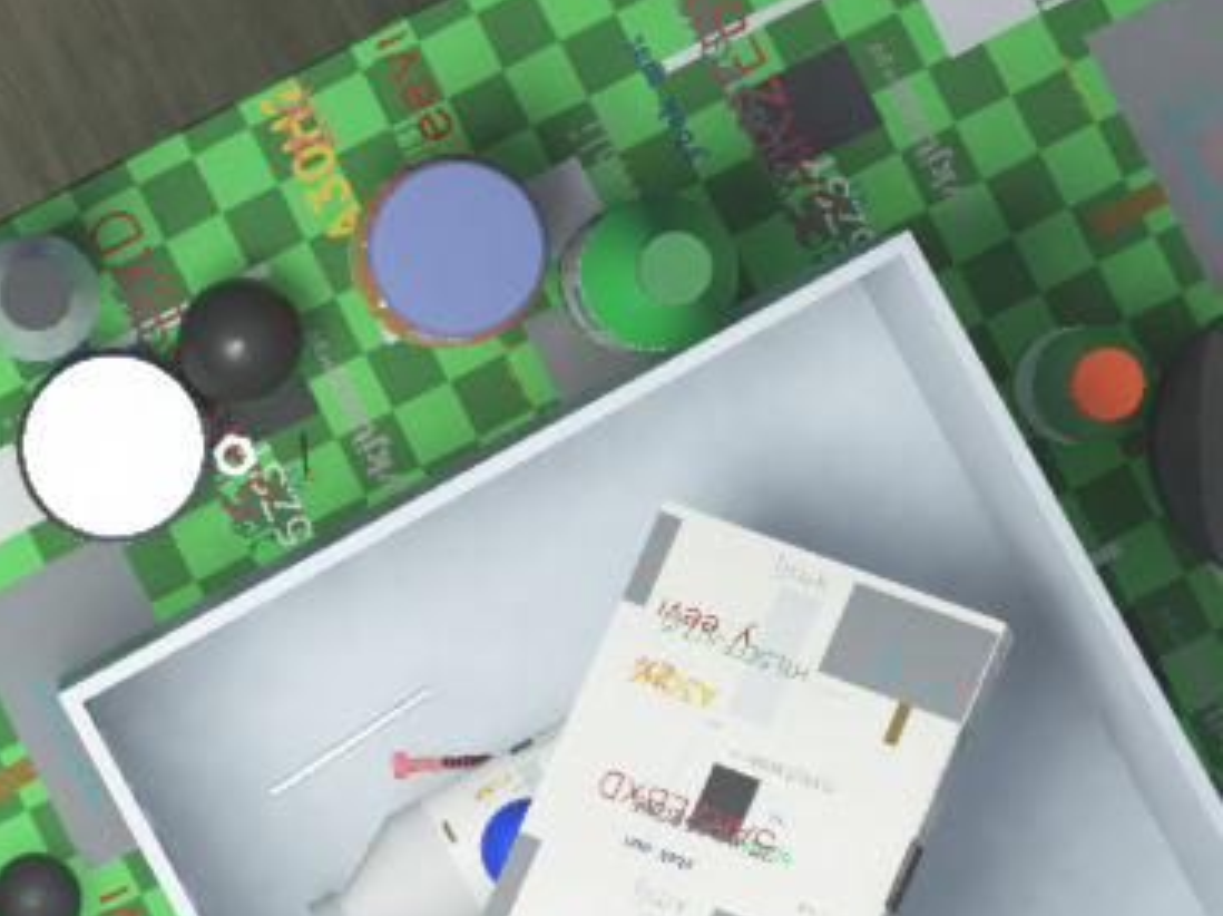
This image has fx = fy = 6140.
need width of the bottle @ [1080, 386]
I'd say 0.05 meters.
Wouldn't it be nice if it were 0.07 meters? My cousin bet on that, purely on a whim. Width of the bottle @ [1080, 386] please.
Looks like 0.05 meters.
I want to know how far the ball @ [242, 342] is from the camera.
The ball @ [242, 342] sits about 2.64 meters away.
